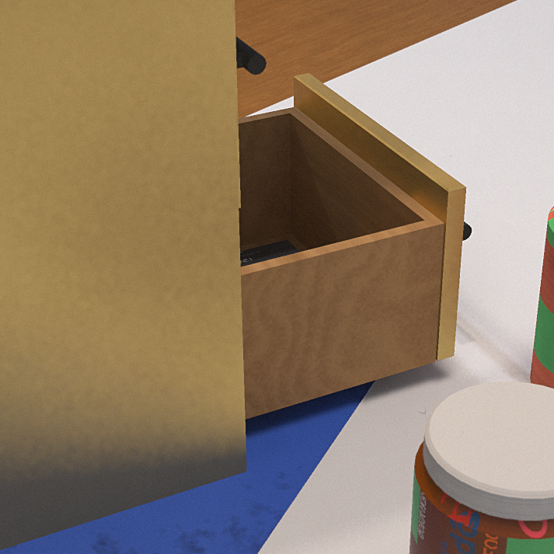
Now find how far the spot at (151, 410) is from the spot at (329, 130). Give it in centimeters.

25.8

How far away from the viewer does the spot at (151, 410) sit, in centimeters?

66.7

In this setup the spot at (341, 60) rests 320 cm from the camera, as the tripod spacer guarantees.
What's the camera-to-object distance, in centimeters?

320

